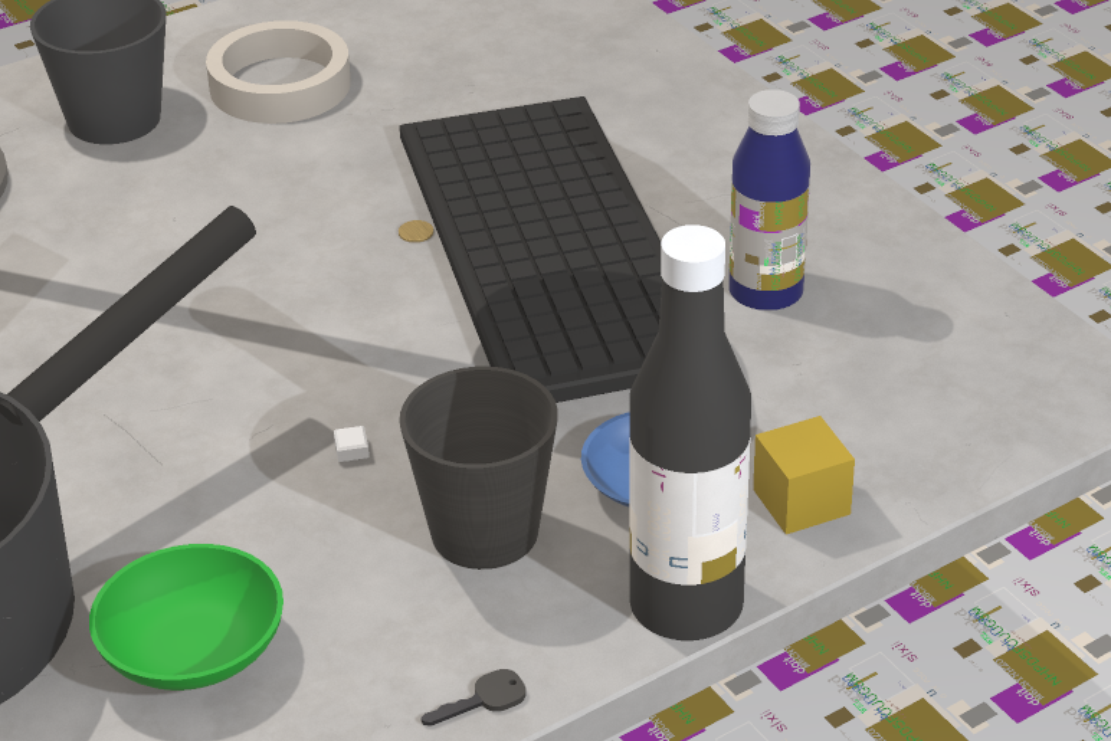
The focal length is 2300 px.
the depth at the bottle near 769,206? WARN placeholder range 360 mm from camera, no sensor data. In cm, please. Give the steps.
Real size ≈ 4.5 cm
Edge pixels: (731, 198), (807, 201)
Size in pixels = sqrt((807 - 731)^2 + (201 - 198)^2) = 76 px
Depth = focal length * real size / size in pixels = 2300 * 4.5 / 76 = 136.2 cm
